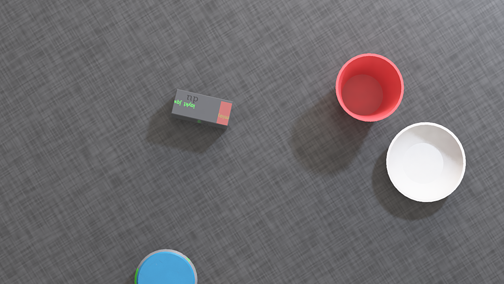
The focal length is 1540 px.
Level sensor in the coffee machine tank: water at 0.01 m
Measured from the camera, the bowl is 1.98 m away.
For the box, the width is 0.04 m.
